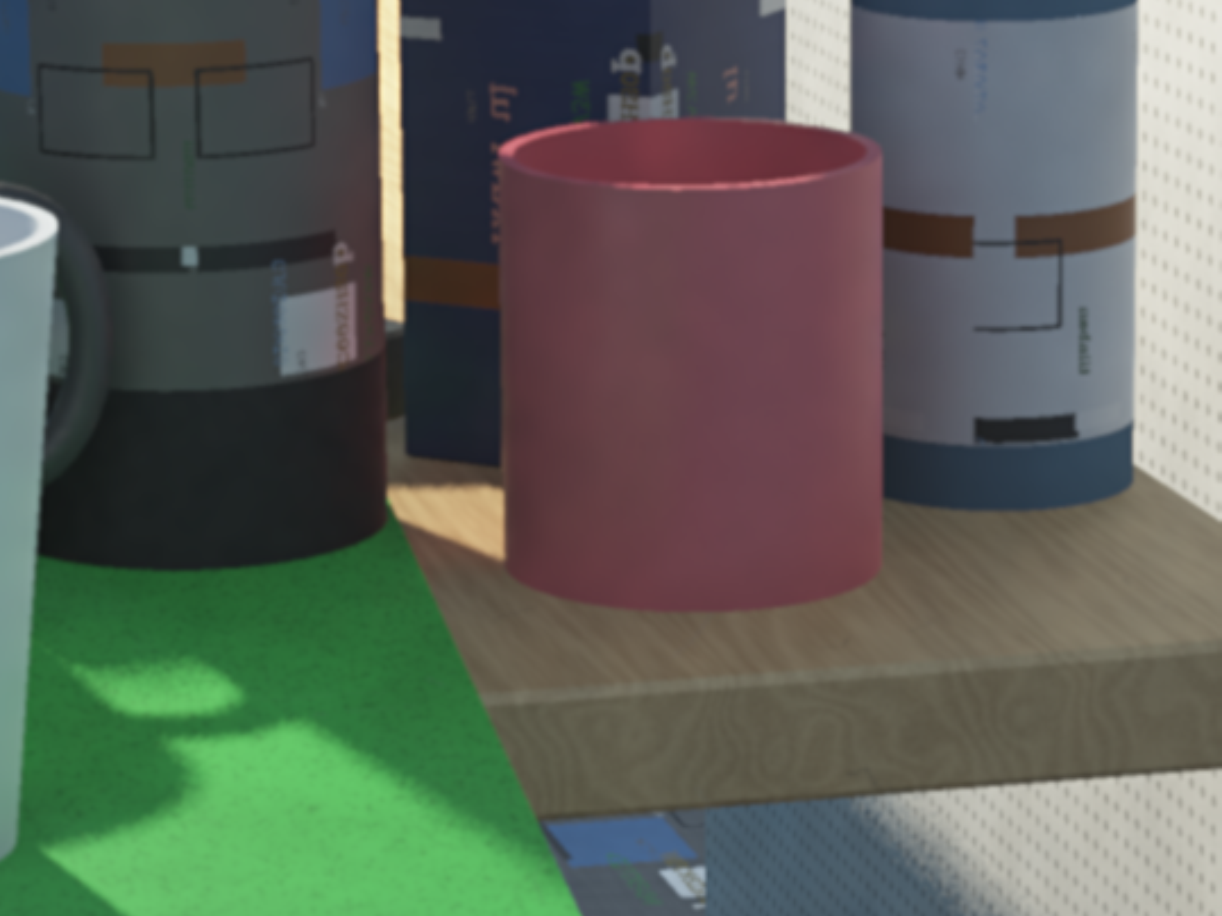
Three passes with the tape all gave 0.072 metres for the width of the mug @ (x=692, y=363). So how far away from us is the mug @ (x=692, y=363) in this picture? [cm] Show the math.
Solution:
Real size = 7.2 cm (given)
Edges: (502, 365), (880, 365)
Size in the image = 880 − 502 = 378 px
Focal length ≈ 5390 px
Depth = focal length × real size ÷ size in the image = 5390 × 7.2 ÷ 378 = 102.7 cm
